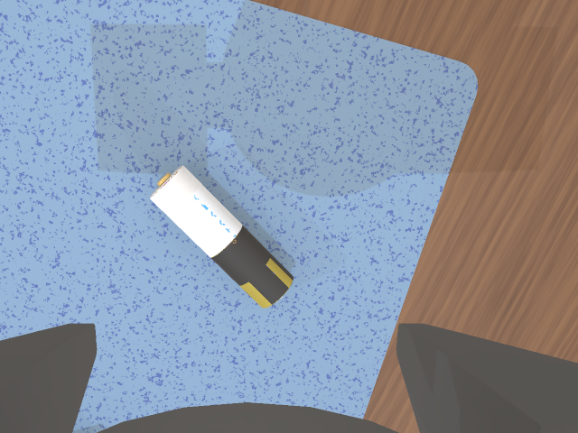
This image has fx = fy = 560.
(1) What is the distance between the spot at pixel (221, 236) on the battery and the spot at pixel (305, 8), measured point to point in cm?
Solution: 7.2cm.
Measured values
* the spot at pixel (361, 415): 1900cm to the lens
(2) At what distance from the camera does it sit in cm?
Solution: Roughly 20.1cm. The 1900cm figure must have the wrong number or unit.
